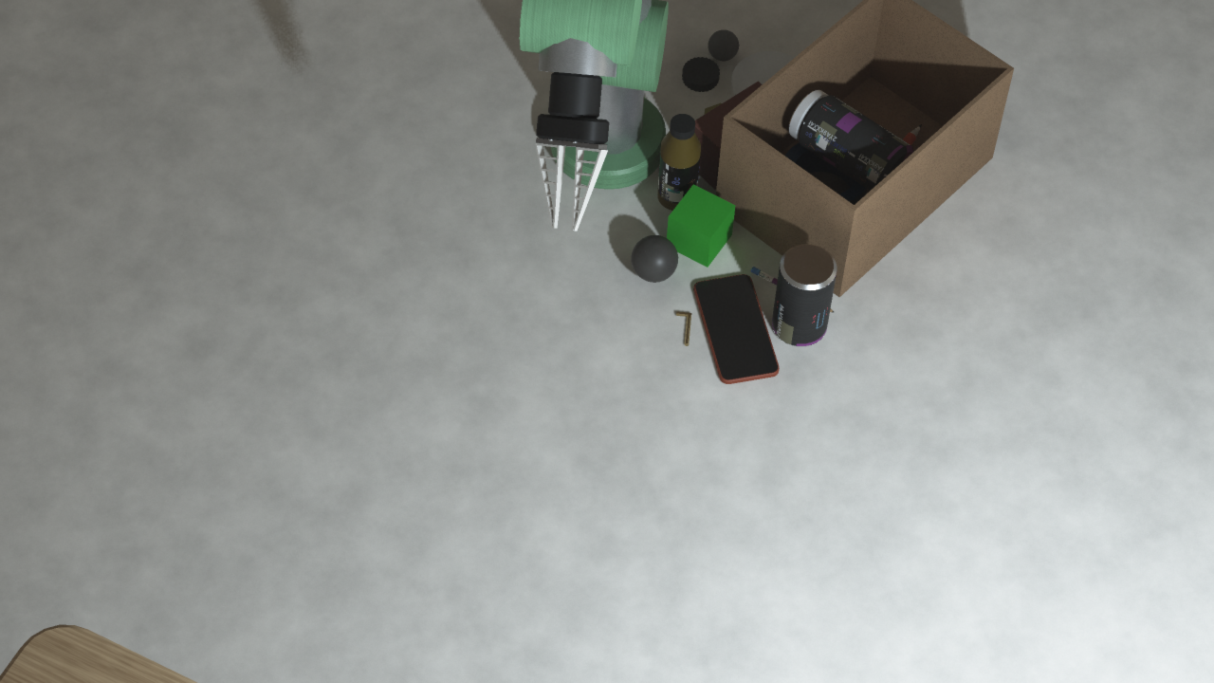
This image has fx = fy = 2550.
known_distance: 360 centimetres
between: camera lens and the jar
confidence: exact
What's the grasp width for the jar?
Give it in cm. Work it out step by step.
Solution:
Distance from the camera ≈ 360.0 cm, as given
Edge pixels: (832, 164), (863, 116)
Size in pixels = √((863 - 832)² + (164 - 116)²) = 57 px
True size = distance from the camera · size in pixels / focal length = 360.0 · 57 / 2550 = 8.0 cm
